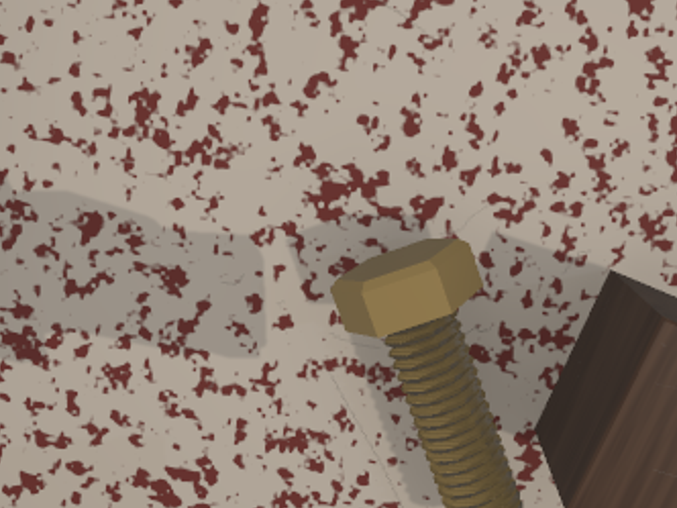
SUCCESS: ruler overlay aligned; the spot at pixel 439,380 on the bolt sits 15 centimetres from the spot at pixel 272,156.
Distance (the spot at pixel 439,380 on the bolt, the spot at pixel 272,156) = 15 centimetres
